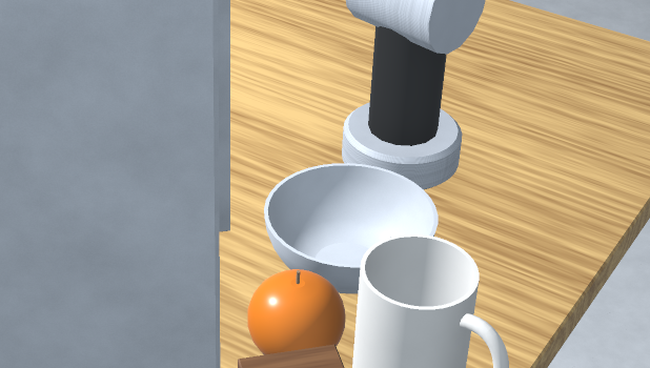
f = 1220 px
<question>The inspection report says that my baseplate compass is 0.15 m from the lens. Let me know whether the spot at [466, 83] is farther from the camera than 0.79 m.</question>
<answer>Yep</answer>
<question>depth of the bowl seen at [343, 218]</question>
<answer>Approx. 0.98 m</answer>
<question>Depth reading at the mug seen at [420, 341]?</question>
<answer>Approx. 0.78 m</answer>
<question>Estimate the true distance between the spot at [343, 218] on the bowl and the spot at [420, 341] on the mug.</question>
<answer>Approx. 0.22 m</answer>
